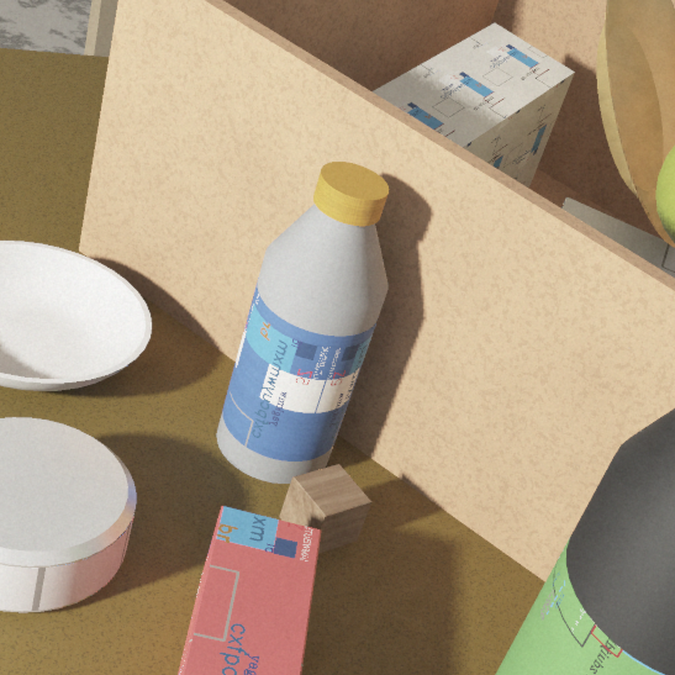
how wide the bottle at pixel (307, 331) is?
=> 2.2 inches.
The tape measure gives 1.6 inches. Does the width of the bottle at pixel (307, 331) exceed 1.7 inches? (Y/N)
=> N.
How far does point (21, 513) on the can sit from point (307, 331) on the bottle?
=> 4.1 inches.
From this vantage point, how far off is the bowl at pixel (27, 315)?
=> 18 inches.
